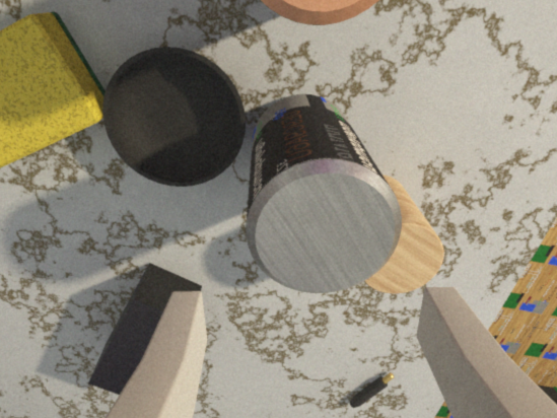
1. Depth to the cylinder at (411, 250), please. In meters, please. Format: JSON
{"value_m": 0.241}
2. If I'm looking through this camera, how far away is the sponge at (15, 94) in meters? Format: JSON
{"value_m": 0.232}
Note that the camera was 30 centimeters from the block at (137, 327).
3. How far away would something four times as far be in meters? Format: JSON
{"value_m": 1.2}
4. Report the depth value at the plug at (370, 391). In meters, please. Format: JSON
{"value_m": 0.391}
